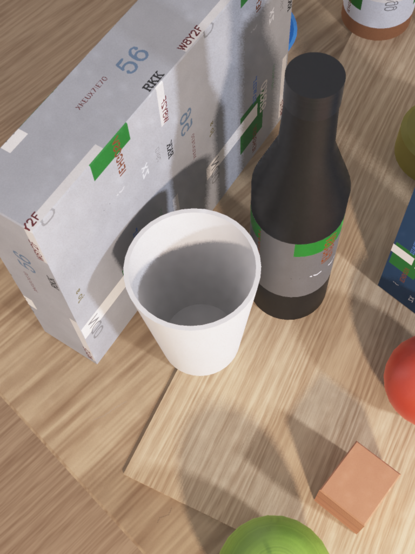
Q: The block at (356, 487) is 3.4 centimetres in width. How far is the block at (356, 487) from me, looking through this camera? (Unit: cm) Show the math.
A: Physical size = 3.4 cm (given)
Endpoints: (334, 470), (379, 505)
Apparent size = √((379 - 334)² + (505 - 470)²) = 57 px
Focal length ≈ 730 px
Distance from the camera = focal length · physical size / apparent size = 730 · 3.4 / 57 = 43.5 cm
